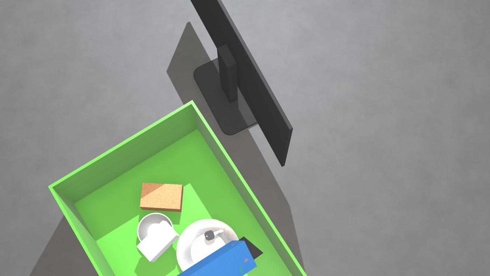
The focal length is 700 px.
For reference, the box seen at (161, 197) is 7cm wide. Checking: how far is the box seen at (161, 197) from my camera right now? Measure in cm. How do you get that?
Physical span ≈ 7.0 cm (as stated)
Edges: (160, 210), (162, 183)
Span in the image = √((162 - 160)² + (210 - 183)²) = 27 px
Distance = focal length × physical span / span in the image = 700 × 7.0 / 27 = 181.5 cm
